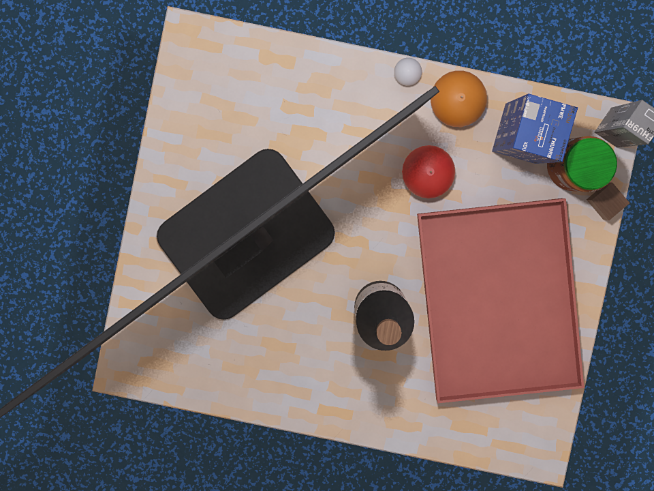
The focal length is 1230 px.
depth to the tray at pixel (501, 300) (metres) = 1.79
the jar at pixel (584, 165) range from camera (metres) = 1.64
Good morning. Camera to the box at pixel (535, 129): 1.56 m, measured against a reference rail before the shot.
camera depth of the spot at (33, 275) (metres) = 2.65
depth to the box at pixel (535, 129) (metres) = 1.56
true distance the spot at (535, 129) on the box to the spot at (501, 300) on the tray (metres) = 0.32
